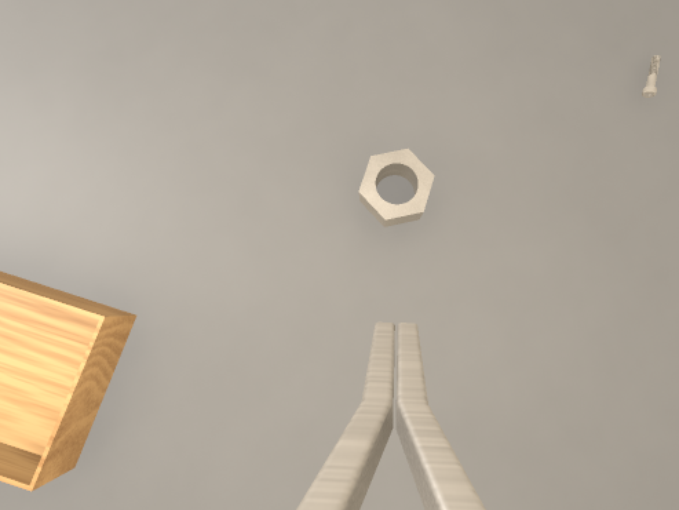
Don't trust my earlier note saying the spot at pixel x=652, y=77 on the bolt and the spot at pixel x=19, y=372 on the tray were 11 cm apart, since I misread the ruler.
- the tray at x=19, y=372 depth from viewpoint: 23 cm
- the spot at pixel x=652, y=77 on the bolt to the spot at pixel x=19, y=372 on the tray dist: 42 cm
